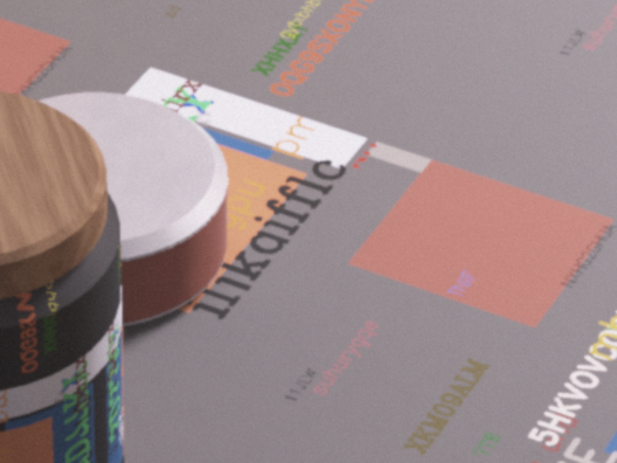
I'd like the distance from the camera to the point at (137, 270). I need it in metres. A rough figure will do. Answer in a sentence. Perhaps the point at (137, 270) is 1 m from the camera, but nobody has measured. I'd estimate 1.09 m.
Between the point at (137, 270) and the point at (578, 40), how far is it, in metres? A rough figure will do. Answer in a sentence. The distance is about 0.22 m.
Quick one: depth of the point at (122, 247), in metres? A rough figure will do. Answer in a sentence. That's 1.09 m.
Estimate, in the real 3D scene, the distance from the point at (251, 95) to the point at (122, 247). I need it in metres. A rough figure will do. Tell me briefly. approx 0.13 m
